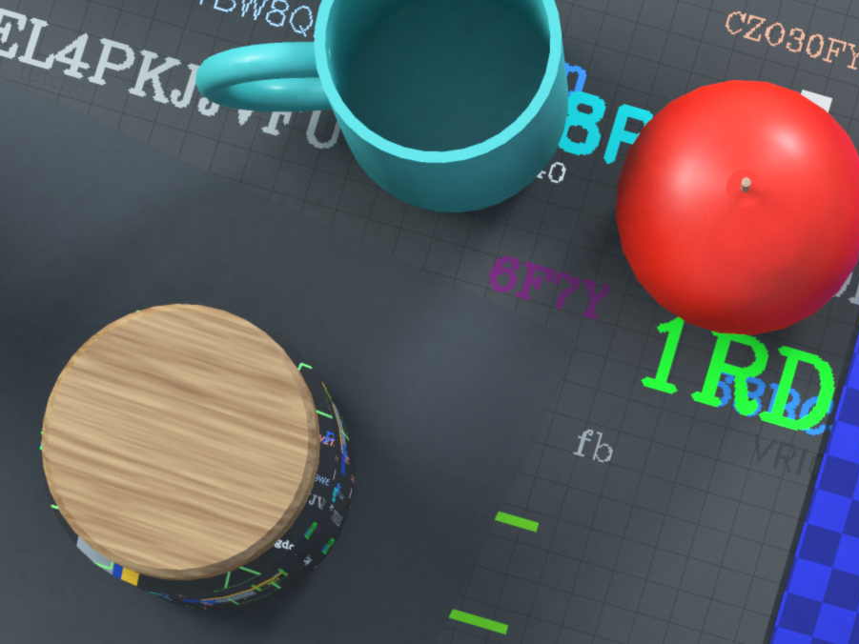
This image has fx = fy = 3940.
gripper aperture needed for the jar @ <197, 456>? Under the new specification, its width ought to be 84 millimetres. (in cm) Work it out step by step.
Depth ≈ 106.1 cm
Edge pixels: (77, 546), (314, 372)
Apparent size = √((314 - 77)² + (546 - 372)²) = 294 px
True size = depth · apparent size / focal length = 106.1 · 294 / 3940 = 7.9 cm
